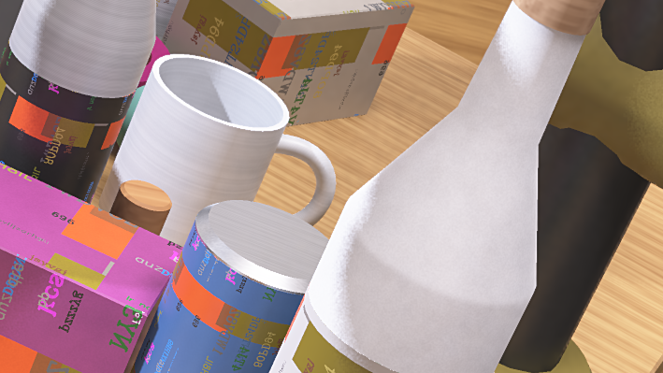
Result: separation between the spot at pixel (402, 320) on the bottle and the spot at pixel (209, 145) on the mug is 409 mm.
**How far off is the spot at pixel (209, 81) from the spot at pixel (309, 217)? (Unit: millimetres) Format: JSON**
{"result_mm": 103}

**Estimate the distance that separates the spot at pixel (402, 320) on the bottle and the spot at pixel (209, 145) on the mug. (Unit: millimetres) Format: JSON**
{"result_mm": 409}

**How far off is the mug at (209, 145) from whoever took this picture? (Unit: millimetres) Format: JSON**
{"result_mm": 1489}

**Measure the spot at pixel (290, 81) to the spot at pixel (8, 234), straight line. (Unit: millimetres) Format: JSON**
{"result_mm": 480}

